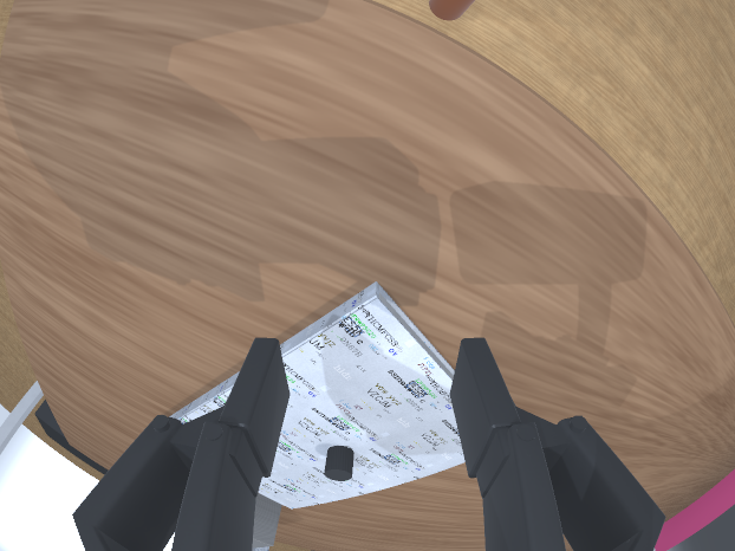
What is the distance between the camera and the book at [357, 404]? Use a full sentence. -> The range from the camera to the book at [357, 404] is 15.9 cm.
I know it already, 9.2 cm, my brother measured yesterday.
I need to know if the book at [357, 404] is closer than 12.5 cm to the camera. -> Yes
